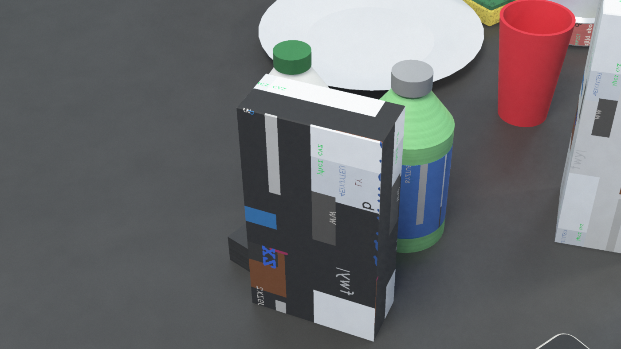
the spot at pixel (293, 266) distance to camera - 638 millimeters
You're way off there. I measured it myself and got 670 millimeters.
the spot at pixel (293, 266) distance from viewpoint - 670 millimeters
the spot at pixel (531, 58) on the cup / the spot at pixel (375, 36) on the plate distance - 230 millimeters
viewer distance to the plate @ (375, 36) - 1018 millimeters
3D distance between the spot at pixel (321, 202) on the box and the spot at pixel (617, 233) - 271 millimeters
